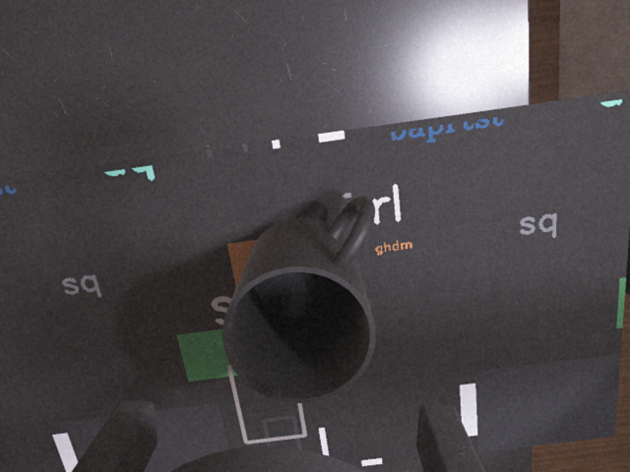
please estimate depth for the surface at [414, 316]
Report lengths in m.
0.342
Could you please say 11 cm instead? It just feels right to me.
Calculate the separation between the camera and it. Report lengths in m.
0.342
